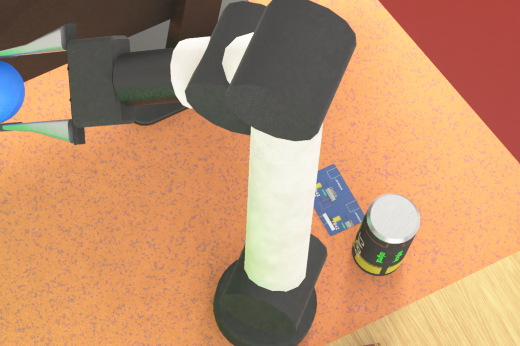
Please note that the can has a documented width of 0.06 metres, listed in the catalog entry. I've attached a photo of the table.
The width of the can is 0.06 metres.
